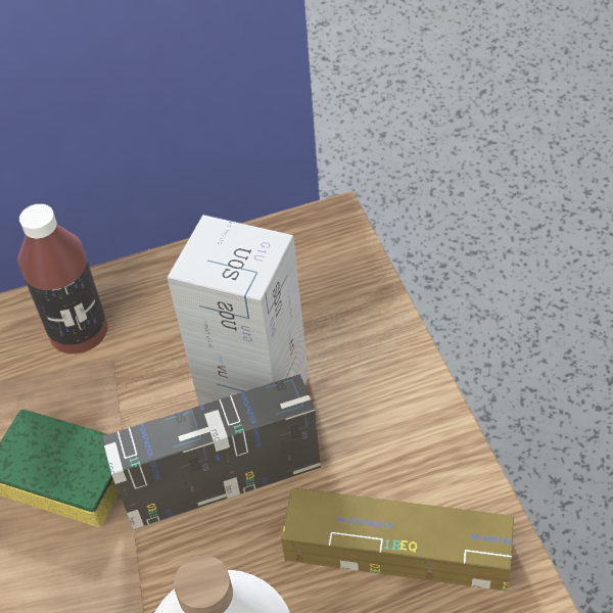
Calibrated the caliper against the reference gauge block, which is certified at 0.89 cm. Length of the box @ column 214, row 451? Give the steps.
Depth ≈ 89.4 cm
Edge pixels: (115, 483), (314, 418)
Apparent span = √((314 − 115)² + (483 − 418)²) = 209 px
Focal length ≈ 1080 px
Real span = depth × apparent span ÷ focal length = 89.4 × 209 ÷ 1080 = 17.3 cm
